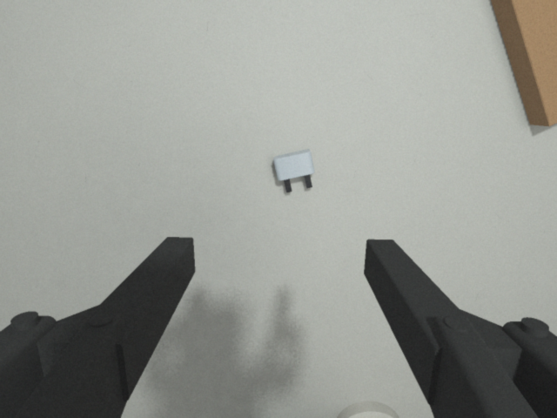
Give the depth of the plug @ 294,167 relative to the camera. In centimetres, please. about 36.1 centimetres
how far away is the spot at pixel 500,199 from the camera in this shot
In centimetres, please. about 38.8 centimetres
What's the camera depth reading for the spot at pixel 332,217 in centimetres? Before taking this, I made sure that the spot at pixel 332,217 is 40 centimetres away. 40 centimetres
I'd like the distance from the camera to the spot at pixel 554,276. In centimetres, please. about 41 centimetres
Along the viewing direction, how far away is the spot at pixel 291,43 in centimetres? about 35.1 centimetres
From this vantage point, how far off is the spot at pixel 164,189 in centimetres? about 39.8 centimetres
